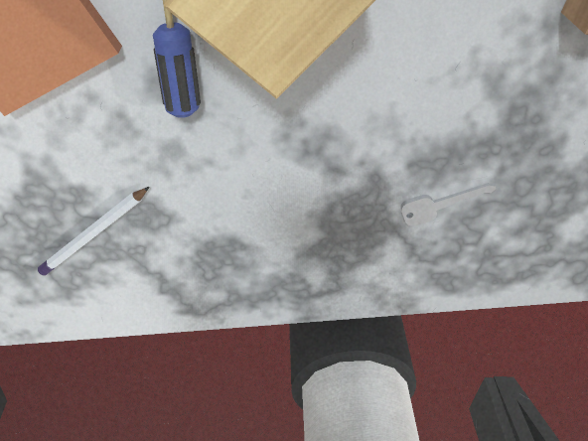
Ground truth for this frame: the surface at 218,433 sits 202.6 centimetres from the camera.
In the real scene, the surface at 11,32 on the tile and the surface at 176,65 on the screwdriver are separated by 7.5 centimetres, point to point.
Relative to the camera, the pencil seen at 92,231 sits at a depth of 32.7 centimetres.
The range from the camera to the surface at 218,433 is 202.6 centimetres.
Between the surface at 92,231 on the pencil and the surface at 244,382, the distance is 159.3 centimetres.
